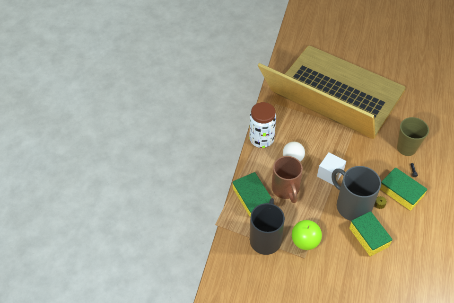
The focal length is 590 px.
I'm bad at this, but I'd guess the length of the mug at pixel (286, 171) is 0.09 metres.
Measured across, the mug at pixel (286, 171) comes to 0.07 metres.
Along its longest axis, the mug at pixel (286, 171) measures 0.11 metres.
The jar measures 0.06 metres across.
